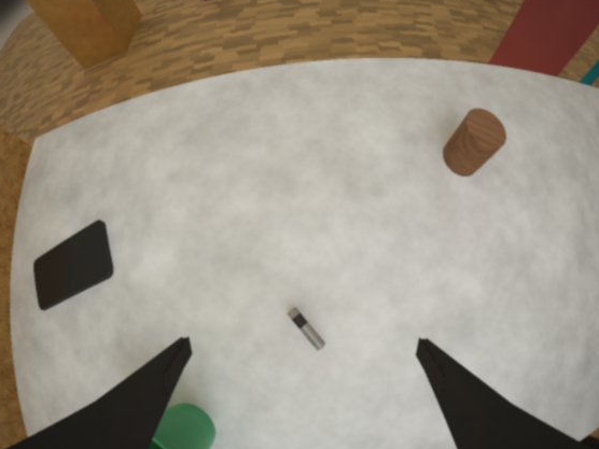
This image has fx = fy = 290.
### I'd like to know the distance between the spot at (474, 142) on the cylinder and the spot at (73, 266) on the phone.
0.459 m

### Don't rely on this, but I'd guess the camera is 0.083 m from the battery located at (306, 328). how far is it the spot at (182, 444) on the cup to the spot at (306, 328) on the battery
0.146 m

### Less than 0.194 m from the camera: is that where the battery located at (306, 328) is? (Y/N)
N

